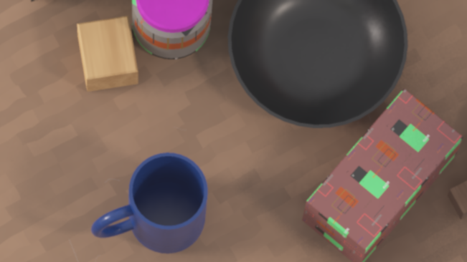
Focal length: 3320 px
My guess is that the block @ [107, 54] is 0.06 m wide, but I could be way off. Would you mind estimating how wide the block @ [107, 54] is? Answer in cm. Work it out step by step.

Depth ≈ 287.4 cm
Edges: (82, 57), (133, 49)
Span in pixels = sqrt((133 - 82)^2 + (57 - 49)^2) = 52 px
Actual span = depth * span in pixels / focal length = 287.4 * 52 / 3320 = 4.5 cm
